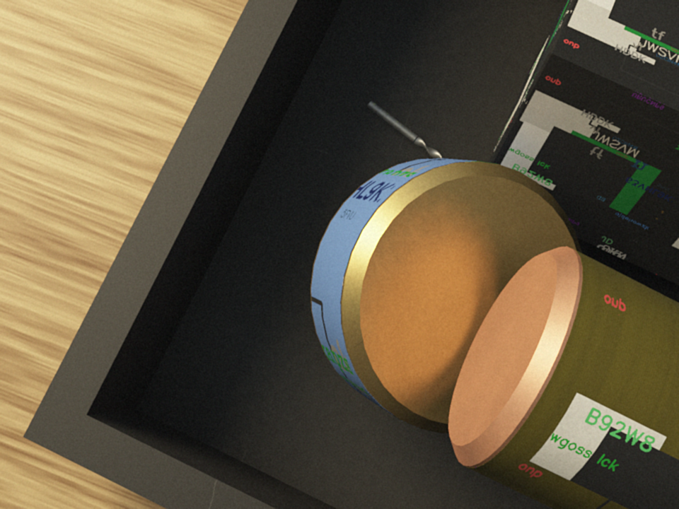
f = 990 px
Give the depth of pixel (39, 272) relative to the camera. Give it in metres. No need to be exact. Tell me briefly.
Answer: 0.37 m.
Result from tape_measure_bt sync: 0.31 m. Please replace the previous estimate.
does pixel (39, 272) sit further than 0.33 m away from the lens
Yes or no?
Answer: No.
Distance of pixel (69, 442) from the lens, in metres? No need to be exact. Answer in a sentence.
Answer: The depth is 0.24 m.
